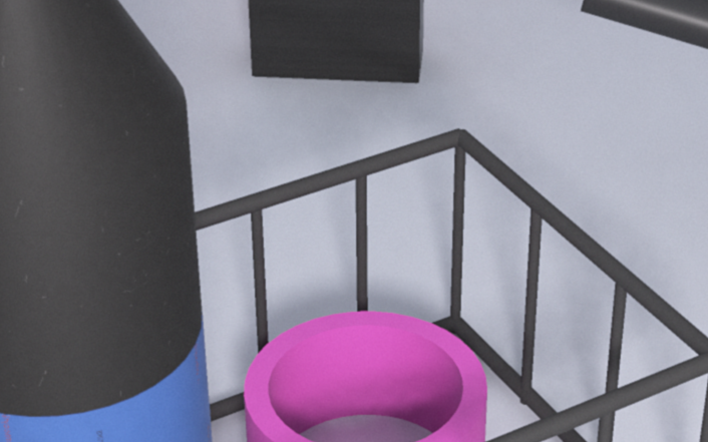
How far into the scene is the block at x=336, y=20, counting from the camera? 38.4 inches
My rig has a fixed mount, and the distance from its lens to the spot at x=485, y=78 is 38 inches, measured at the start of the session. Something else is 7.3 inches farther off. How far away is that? 45.3 inches
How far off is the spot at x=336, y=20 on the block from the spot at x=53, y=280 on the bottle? 18.5 inches
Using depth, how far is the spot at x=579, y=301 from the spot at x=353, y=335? 5.2 inches
